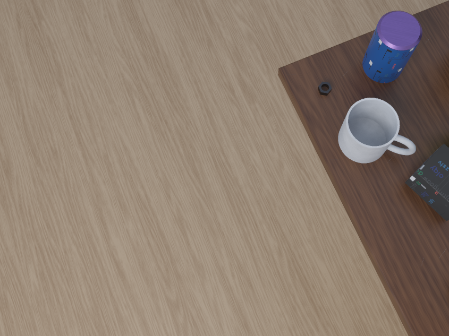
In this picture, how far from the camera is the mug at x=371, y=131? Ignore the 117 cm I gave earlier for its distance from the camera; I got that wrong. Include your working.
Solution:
Actual size ≈ 9.2 cm
Endpoints: (338, 136), (399, 124)
Apparent size = √((399 − 338)² + (136 − 124)²) = 62 px
Focal length ≈ 540 px
Depth = focal length × actual size / apparent size = 540 × 9.2 / 62 = 80.1 cm
